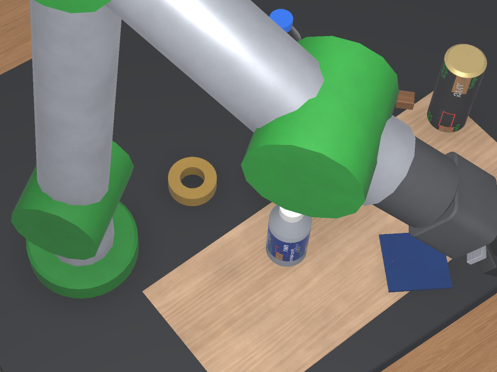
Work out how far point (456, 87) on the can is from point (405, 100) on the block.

Straight-line distance, point (456, 87) on the can to point (405, 100) on the block: 0.11 m.

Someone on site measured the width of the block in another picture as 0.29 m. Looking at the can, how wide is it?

The true width of the can is 0.05 m.

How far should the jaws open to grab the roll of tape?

The physical width of the roll of tape comes out to 0.06 m.

